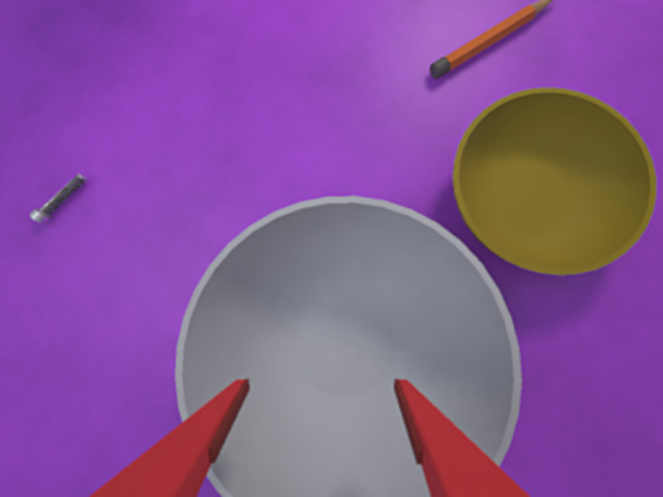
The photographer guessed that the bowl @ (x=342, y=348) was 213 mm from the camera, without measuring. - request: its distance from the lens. 183 mm
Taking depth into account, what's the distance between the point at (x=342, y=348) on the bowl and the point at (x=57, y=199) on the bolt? 202 mm
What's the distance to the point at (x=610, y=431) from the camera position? 173 mm
